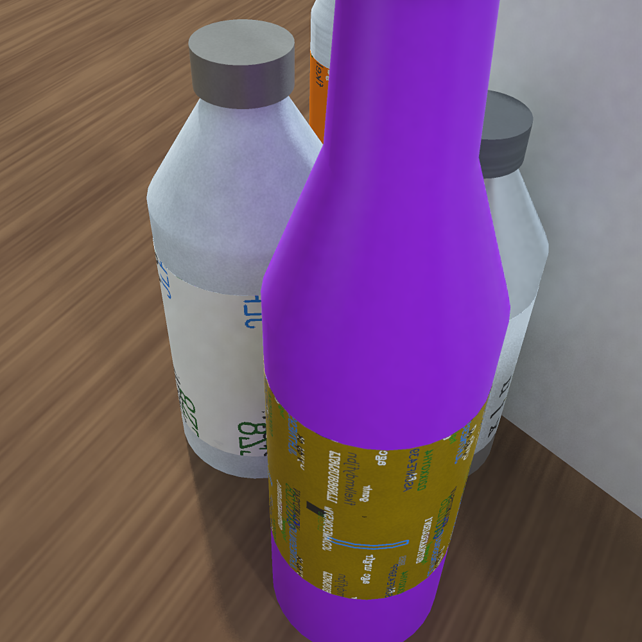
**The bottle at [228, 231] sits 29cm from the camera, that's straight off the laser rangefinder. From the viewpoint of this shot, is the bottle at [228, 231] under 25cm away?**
no

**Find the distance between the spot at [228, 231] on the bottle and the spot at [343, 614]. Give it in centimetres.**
16

